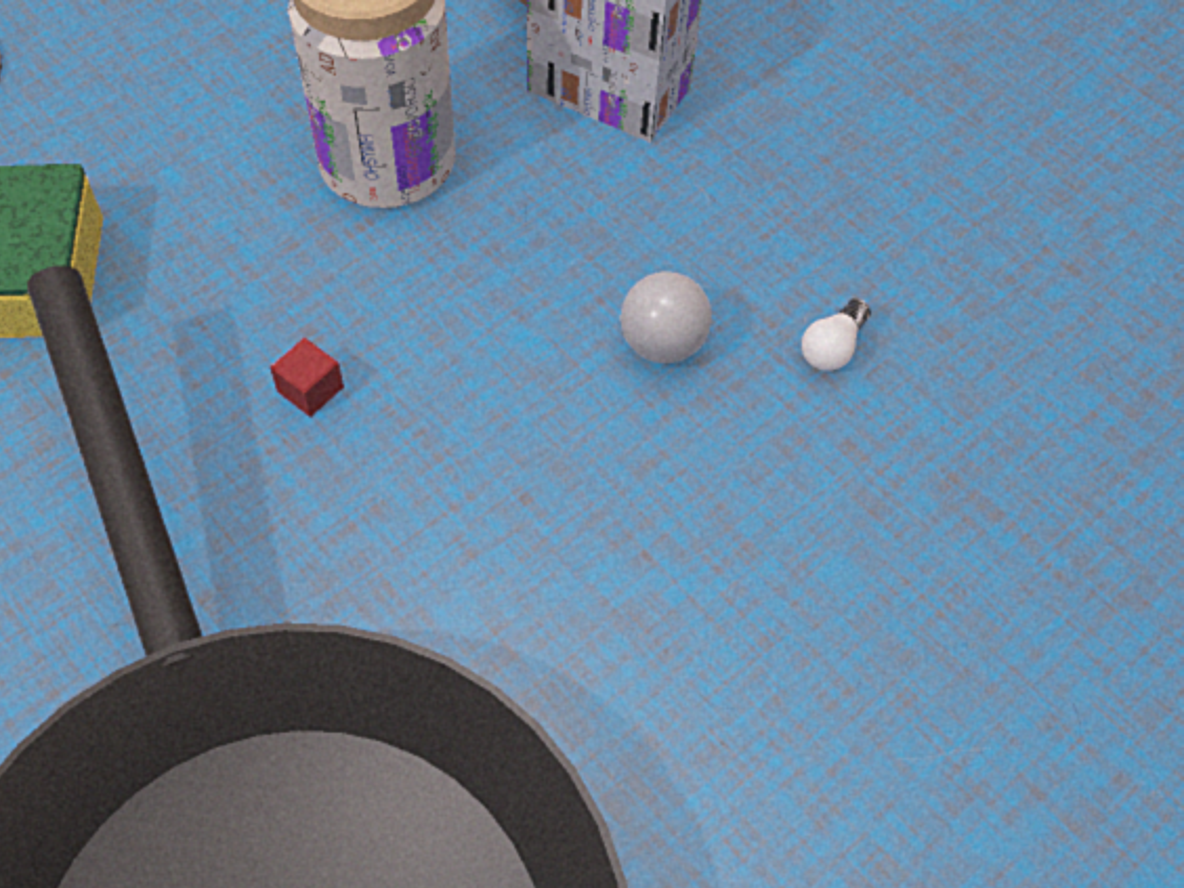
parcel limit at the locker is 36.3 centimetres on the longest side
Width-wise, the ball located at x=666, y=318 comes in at 3.8 centimetres.
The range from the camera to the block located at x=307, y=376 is 58.2 centimetres.
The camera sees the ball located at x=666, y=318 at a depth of 57.7 centimetres.
